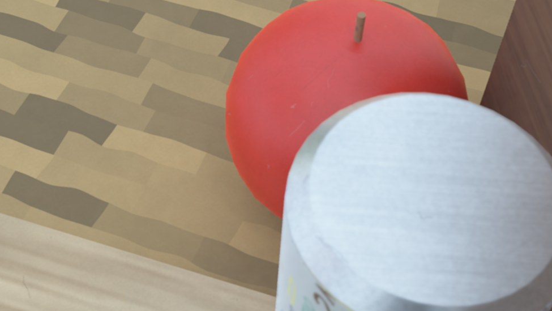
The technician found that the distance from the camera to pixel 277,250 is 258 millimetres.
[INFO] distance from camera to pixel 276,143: 222 millimetres.
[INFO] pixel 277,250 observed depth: 258 millimetres.
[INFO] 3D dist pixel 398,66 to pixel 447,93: 16 millimetres.
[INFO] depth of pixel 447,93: 226 millimetres.
